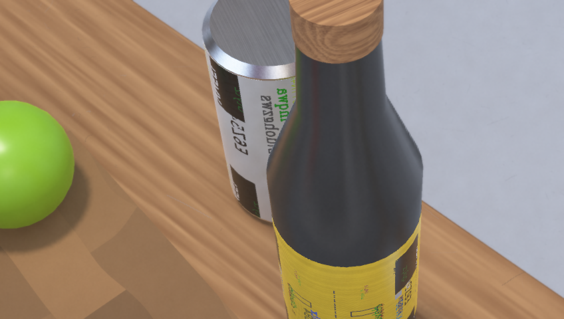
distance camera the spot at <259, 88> Maybe 473 mm.
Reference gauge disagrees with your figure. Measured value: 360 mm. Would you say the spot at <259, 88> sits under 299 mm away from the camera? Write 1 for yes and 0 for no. 0
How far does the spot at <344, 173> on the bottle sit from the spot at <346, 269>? Straight line: 38 mm.
